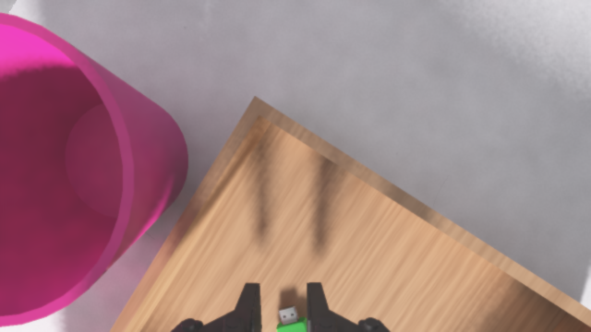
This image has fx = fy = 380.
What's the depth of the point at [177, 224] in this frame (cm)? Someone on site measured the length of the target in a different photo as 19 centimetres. 13.7 centimeters.
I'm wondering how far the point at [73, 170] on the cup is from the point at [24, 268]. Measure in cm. 5.8 centimeters.
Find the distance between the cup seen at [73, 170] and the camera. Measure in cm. 17.5 centimeters.
